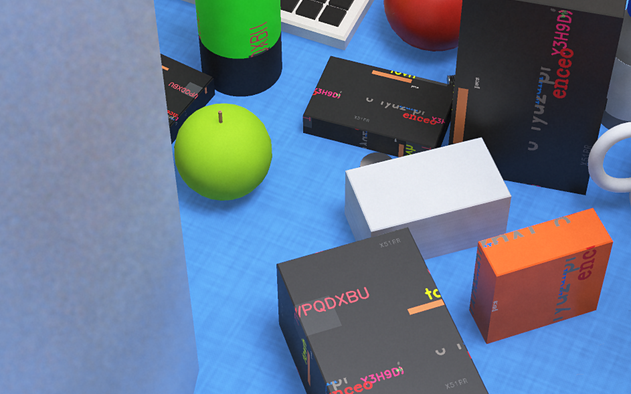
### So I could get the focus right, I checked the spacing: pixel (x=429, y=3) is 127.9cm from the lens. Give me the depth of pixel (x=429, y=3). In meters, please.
1.279

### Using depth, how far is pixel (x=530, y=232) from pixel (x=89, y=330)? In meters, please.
0.429

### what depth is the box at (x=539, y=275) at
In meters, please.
1.097

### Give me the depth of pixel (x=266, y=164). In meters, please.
1.208

